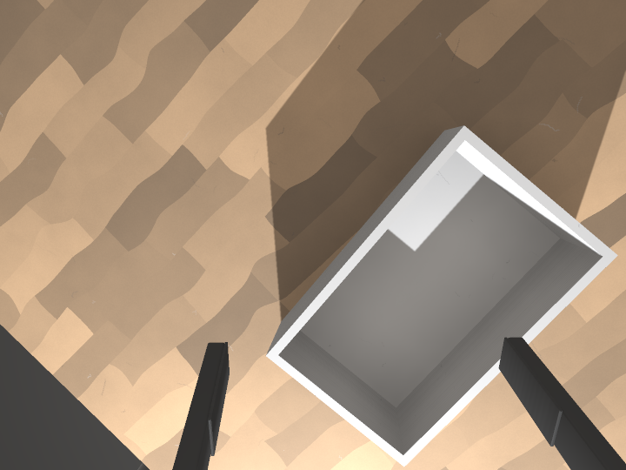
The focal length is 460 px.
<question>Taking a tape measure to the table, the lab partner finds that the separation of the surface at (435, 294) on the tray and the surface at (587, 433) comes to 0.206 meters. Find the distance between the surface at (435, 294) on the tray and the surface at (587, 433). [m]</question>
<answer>0.206 meters</answer>
